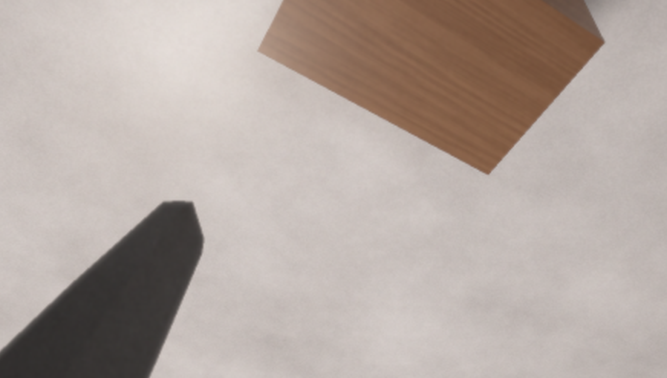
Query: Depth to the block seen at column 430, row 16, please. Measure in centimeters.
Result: Roughly 13.3 centimeters.
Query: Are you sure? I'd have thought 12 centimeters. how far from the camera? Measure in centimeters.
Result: Roughly 13.3 centimeters.
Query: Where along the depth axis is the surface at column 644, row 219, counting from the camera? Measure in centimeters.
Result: Roughly 21.5 centimeters.
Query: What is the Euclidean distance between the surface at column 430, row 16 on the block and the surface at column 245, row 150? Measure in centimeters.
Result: Roughly 11 centimeters.
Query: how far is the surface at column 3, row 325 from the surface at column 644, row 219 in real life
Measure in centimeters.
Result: Roughly 29.7 centimeters.
